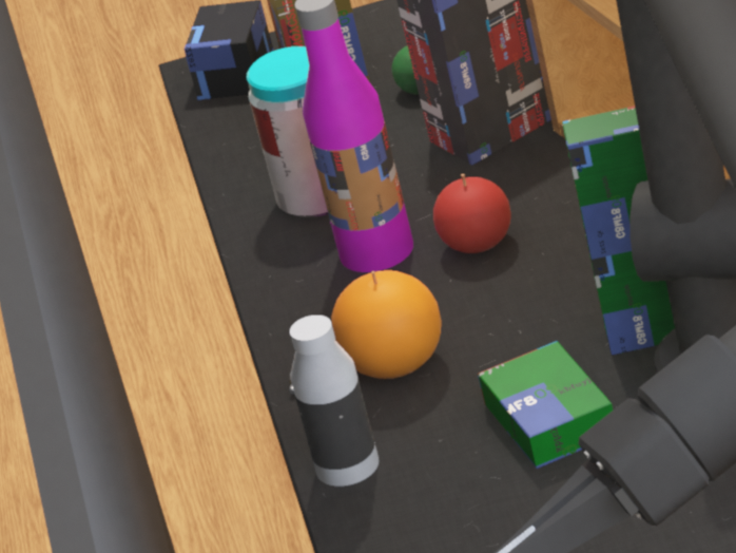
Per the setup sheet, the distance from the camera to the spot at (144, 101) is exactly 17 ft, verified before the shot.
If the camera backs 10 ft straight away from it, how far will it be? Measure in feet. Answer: 27
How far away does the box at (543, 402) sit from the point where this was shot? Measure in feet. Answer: 9.4
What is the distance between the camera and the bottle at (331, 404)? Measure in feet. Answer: 9.3
